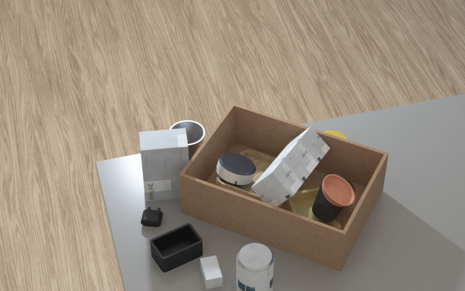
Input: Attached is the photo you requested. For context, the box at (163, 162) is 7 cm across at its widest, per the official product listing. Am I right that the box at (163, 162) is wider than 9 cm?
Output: No
